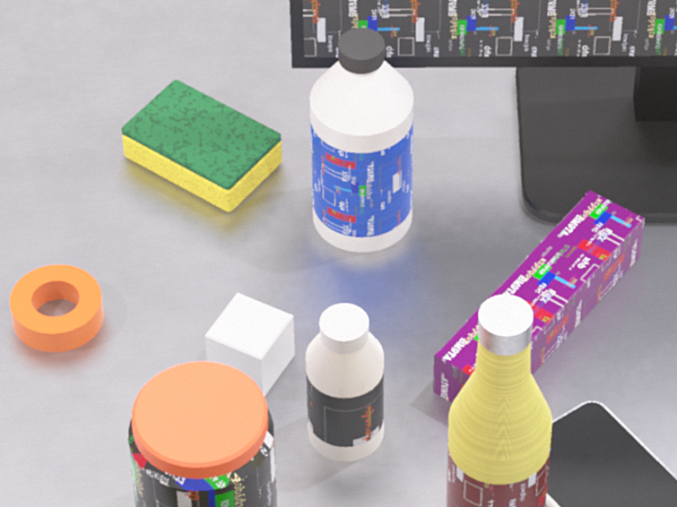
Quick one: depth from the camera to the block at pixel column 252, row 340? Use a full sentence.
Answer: Relative to the camera, the block at pixel column 252, row 340 sits at a depth of 1.73 metres.
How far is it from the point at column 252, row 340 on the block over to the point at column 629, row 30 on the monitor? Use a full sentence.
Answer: In the real scene, the point at column 252, row 340 on the block and the point at column 629, row 30 on the monitor are separated by 0.34 metres, point to point.
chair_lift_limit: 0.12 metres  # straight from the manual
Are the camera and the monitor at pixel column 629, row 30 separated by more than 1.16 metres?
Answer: yep
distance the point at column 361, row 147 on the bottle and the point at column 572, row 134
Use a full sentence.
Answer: The Euclidean distance from the point at column 361, row 147 on the bottle to the point at column 572, row 134 measures 0.2 metres.
